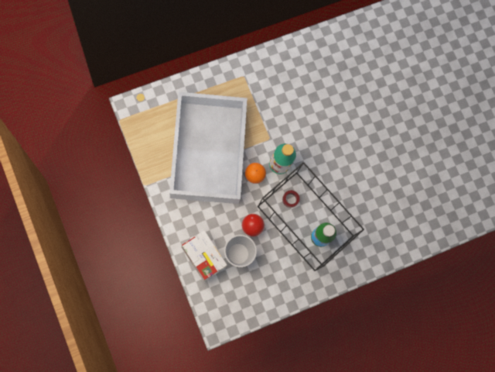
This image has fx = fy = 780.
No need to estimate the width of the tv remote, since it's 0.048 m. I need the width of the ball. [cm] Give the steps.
Distance from the camera: about 221.0 cm
Opposite edges: (244, 217), (260, 233)
Apparent span = sqrt((260 - 244)^2 + (233 - 217)^2) = 23 px
True span = distance from the camera * apparent span / focal length = 221.0 * 23 / 780 = 6.5 cm
